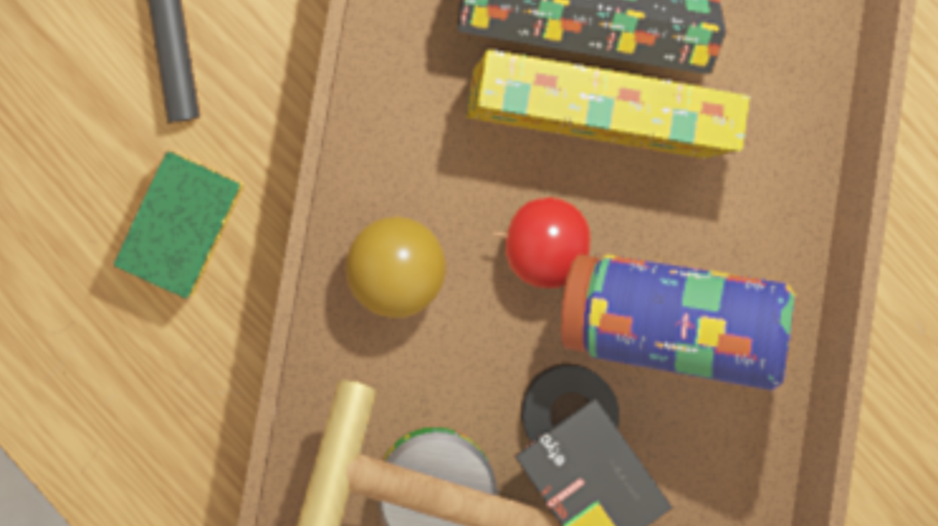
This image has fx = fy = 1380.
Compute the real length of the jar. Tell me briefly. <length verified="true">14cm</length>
Along its longest axis, the jar measures 14cm.
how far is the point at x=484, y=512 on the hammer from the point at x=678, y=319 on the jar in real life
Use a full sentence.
The distance from the point at x=678, y=319 on the jar to the point at x=484, y=512 on the hammer is 18.7cm.
